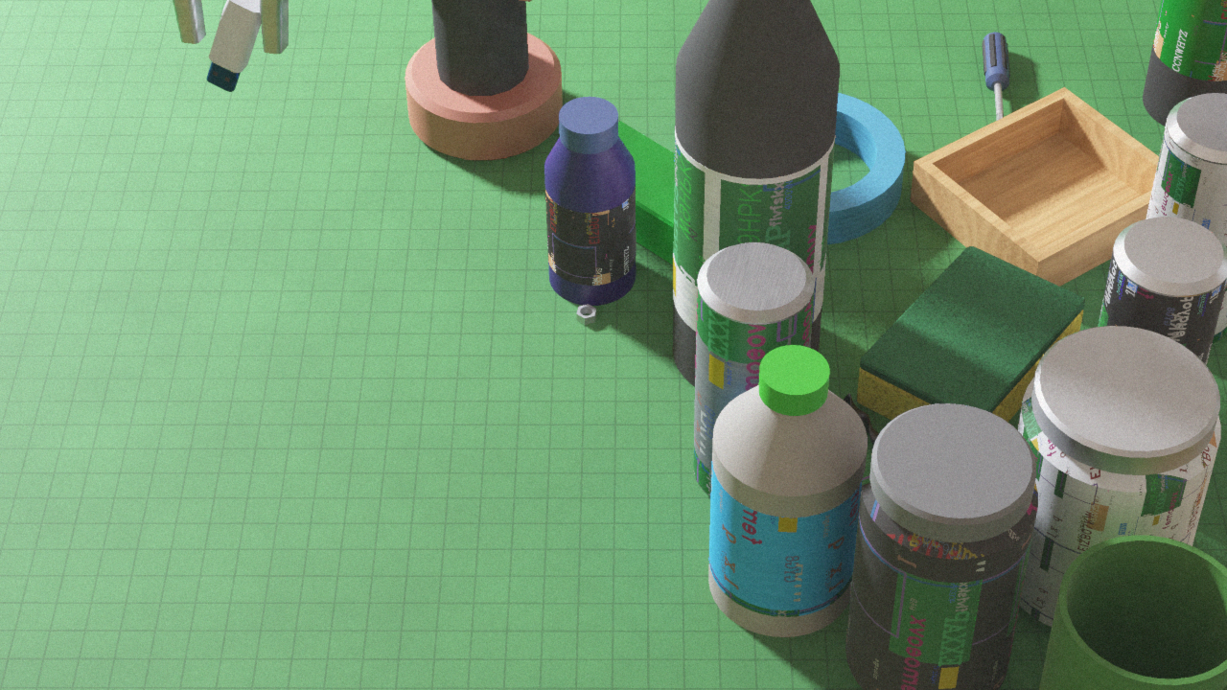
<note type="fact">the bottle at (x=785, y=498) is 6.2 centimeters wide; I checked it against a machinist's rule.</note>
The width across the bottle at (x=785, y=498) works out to 6.2 centimeters.
